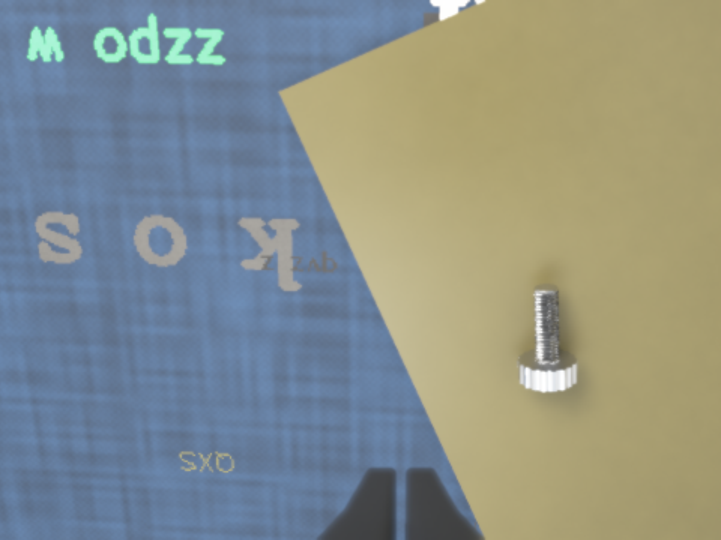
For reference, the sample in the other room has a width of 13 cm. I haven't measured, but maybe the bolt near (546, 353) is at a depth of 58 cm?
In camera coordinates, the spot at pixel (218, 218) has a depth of 20.5 cm.
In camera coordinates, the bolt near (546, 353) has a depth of 19.4 cm.
